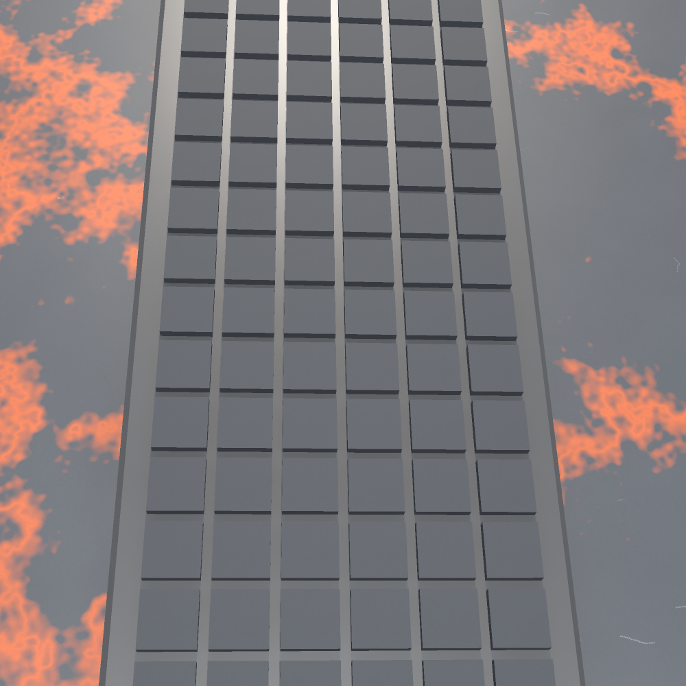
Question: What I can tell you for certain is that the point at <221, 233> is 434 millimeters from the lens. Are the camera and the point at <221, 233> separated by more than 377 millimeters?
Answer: Yep.

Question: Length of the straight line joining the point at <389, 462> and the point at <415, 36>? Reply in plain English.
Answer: 219 millimeters

